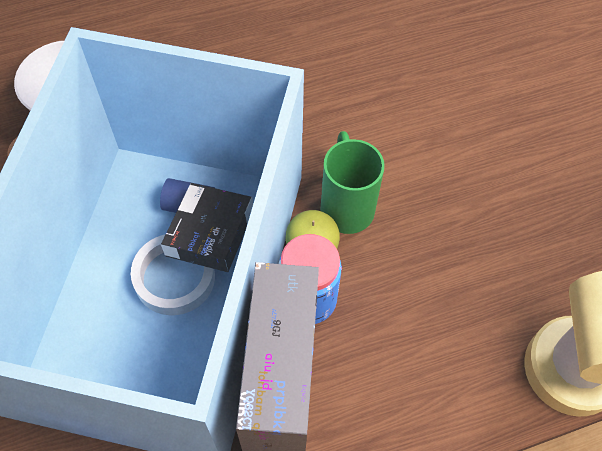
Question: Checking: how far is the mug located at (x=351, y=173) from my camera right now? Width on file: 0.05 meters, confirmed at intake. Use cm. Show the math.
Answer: Actual size ≈ 5.0 cm (from the question)
Endpoints: (323, 177), (379, 189)
Size in the image = √((379 − 323)² + (189 − 177)²) = 57 px
Focal length ≈ 740 px
Distance = focal length × actual size / size in the image = 740 × 5.0 / 57 = 64.9 cm
